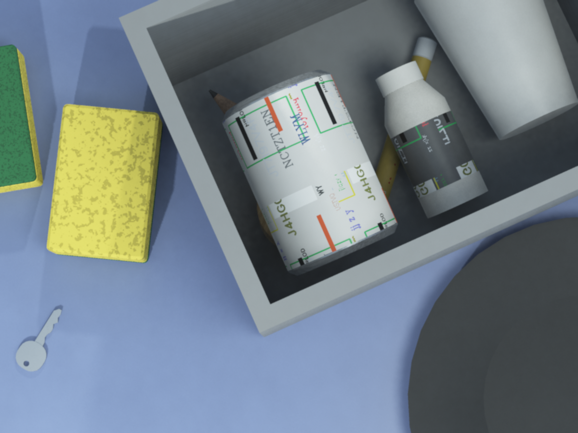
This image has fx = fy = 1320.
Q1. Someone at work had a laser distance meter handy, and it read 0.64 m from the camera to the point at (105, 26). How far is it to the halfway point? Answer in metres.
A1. That comes to 0.32 metres.

